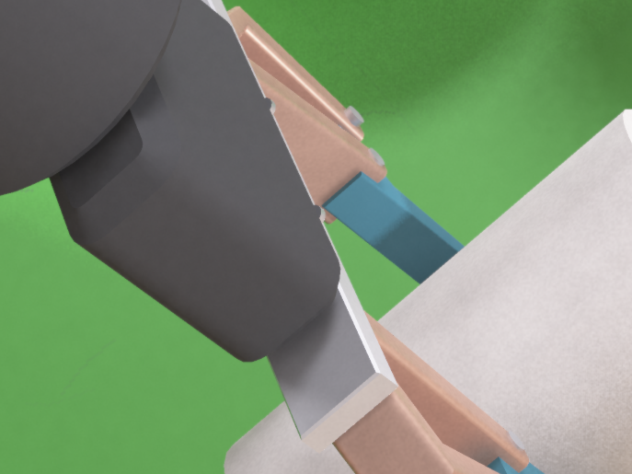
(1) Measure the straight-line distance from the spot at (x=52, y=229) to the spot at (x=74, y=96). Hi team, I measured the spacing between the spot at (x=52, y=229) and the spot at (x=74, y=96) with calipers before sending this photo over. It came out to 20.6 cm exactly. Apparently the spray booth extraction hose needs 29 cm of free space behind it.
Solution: 20.6 cm
